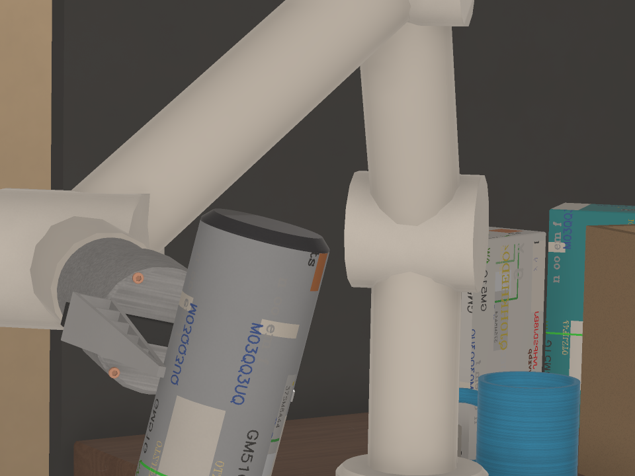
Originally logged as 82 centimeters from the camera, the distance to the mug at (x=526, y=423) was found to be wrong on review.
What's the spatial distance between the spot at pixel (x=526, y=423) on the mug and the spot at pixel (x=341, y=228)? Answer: 35 centimeters
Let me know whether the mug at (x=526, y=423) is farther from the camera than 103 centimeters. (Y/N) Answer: Y
